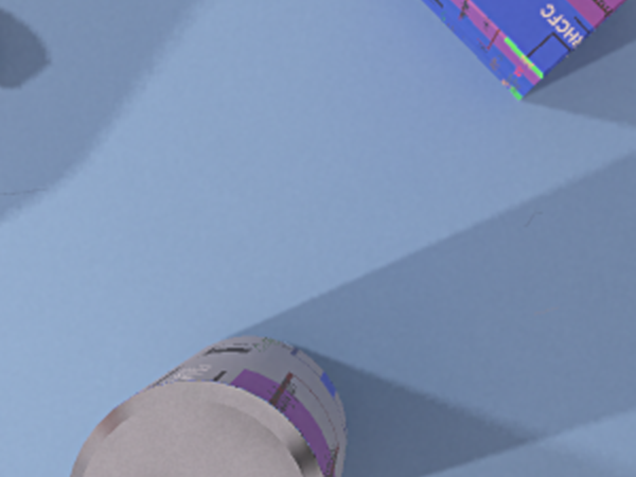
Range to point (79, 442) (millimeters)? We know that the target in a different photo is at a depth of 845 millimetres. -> 400 millimetres
